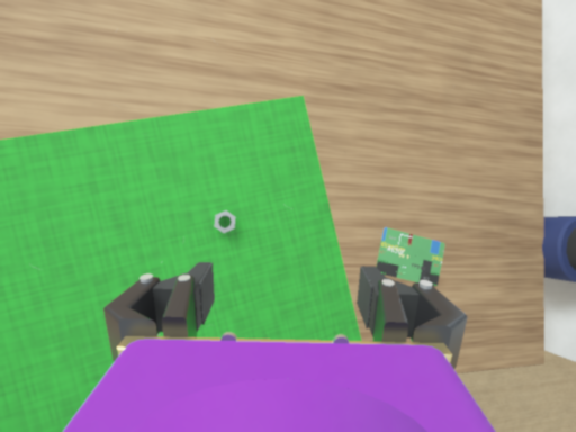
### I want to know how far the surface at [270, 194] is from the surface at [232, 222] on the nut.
0.051m

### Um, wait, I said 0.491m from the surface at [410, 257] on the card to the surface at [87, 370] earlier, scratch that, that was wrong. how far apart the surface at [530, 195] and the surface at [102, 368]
0.538m

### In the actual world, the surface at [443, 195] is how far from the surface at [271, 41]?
0.269m

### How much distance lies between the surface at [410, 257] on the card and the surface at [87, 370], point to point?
0.348m

